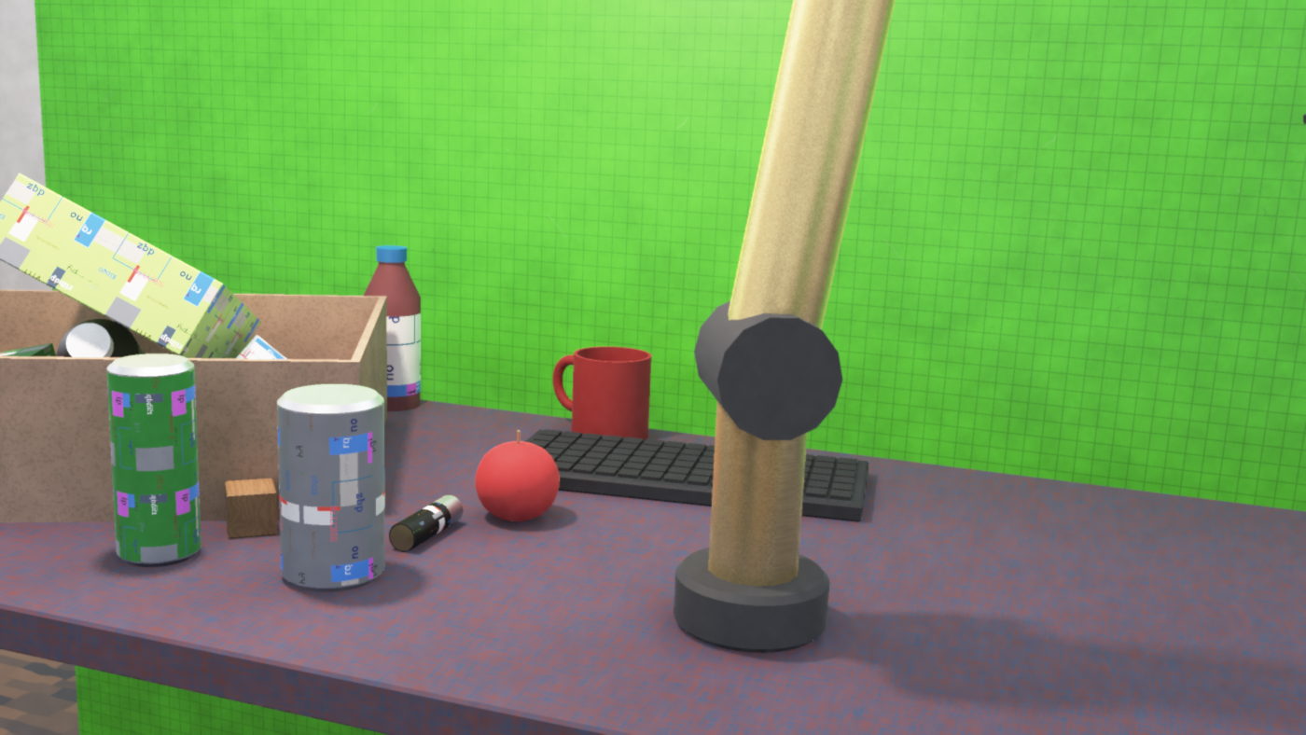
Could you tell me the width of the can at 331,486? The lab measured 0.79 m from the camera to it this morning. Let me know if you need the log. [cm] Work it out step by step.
Depth ≈ 79.0 cm (from the question)
Endpoints: (279, 488), (383, 487)
Size in the image = √((383 - 279)² + (488 - 487)²) = 104 px
Focal length ≈ 1250 px
Physical size = depth · size in the image / focal length = 79.0 · 104 / 1250 = 6.6 cm
